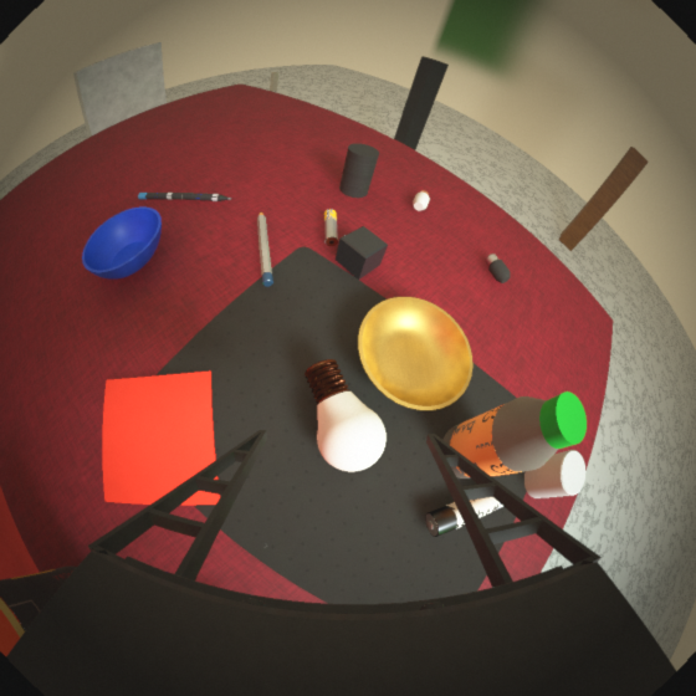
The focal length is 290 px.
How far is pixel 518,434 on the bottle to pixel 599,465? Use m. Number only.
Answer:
1.43
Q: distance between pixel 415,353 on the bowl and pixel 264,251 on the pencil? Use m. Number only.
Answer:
0.18
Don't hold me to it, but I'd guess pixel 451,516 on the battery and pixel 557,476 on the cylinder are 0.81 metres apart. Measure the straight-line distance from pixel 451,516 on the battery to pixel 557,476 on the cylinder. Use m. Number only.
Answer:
0.1
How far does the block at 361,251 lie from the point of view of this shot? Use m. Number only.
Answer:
0.25
